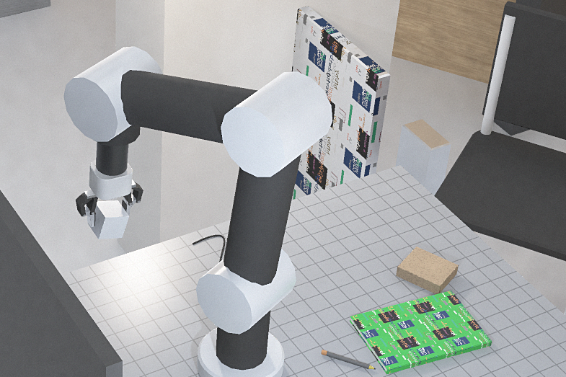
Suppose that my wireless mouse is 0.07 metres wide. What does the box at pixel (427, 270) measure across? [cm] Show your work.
Distance from the camera: about 237.6 cm
Opposite edges: (403, 260), (449, 280)
Size in the image = sqrt((449 - 403)^2 + (280 - 260)^2) = 50 px
Focal length: about 1330 px
True size = distance from the camera * size in the image / focal length = 237.6 * 50 / 1330 = 8.9 cm
